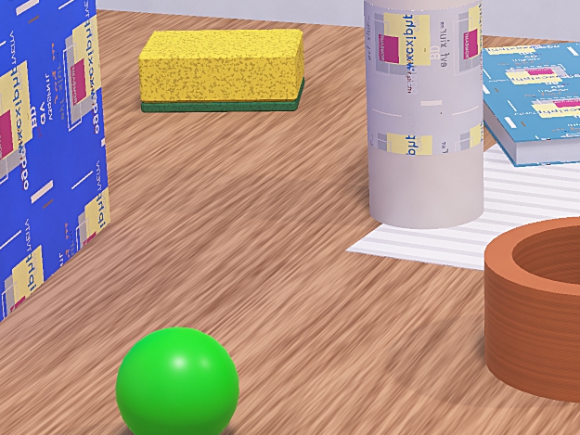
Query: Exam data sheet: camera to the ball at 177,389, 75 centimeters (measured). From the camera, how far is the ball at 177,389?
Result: The ball at 177,389 sits 75 centimeters from the camera.
